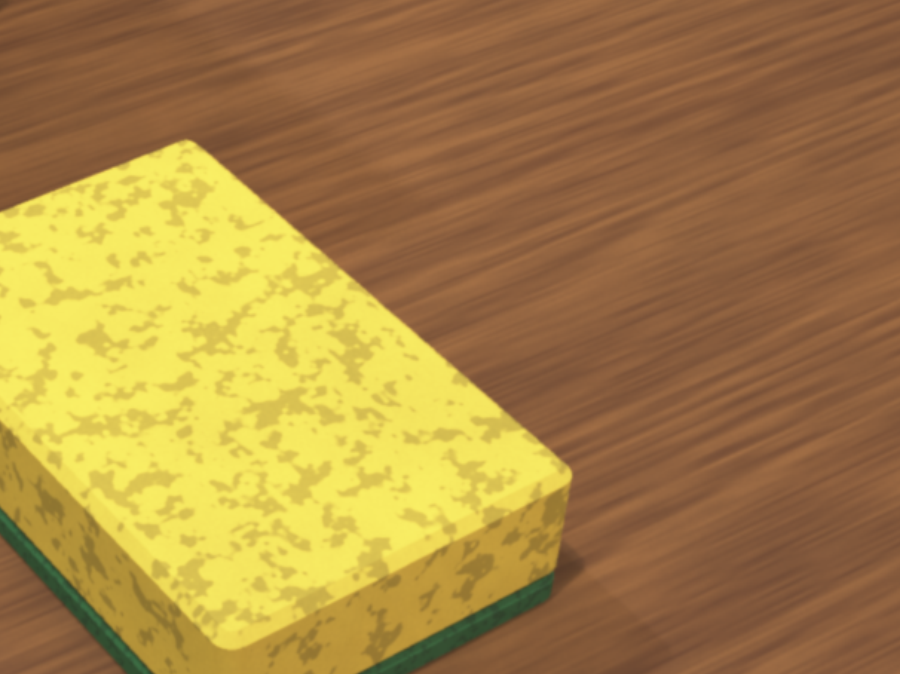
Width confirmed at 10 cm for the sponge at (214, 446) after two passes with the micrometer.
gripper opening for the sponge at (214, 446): 10 cm
